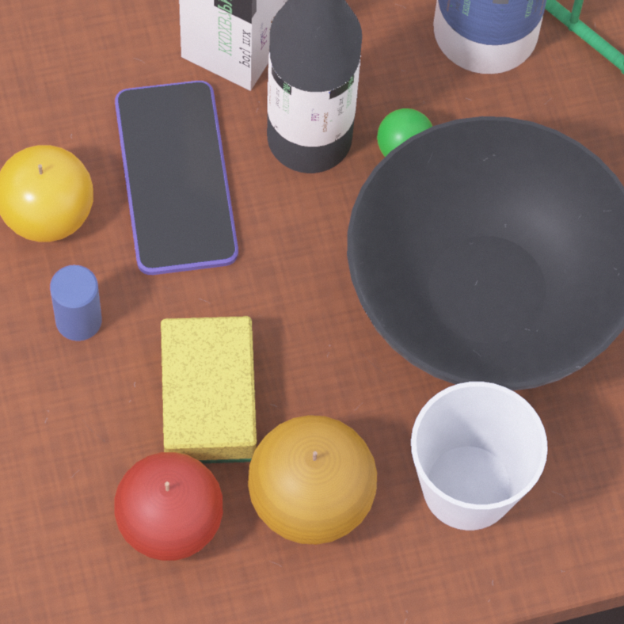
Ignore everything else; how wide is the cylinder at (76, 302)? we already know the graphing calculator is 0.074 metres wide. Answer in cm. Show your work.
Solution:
Depth: about 156.8 cm
Endpoints: (53, 306), (99, 299)
Apparent size = sqrt((99 - 53)^2 + (306 - 299)^2) = 47 px
Focal length: about 2410 px
Actual size = depth * apparent size / focal length = 156.8 * 47 / 2410 = 3.1 cm
